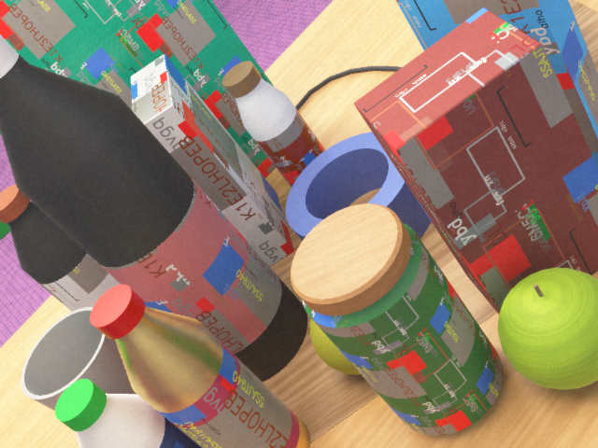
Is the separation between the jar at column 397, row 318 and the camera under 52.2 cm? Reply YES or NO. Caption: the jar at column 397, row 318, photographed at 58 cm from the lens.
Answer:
NO
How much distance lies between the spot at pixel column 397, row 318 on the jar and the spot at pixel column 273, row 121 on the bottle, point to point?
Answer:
about 37.3 cm
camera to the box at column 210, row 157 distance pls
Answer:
about 84.6 cm
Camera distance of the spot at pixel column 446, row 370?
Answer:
about 62.3 cm
